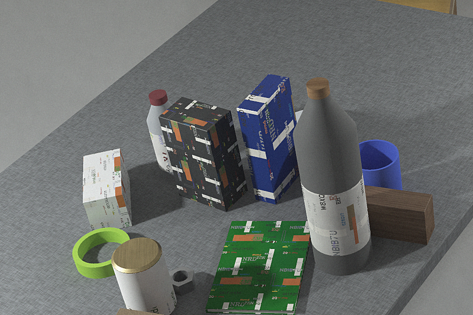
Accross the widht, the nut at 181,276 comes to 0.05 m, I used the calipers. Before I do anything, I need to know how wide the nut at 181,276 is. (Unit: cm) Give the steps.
Physical span ≈ 5.0 cm, as given
Answer: 5.0 cm
